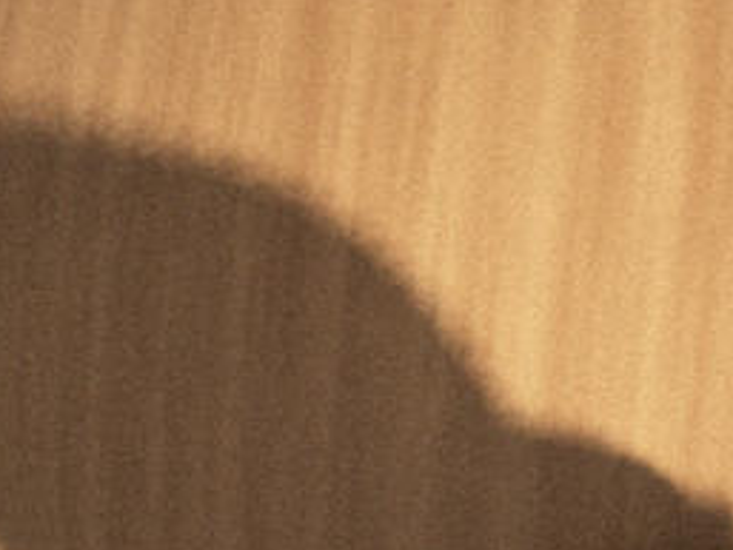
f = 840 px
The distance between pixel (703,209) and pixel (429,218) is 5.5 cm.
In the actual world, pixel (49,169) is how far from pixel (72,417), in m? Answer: approx. 0.067 meters
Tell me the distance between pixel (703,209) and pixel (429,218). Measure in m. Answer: 0.055 meters
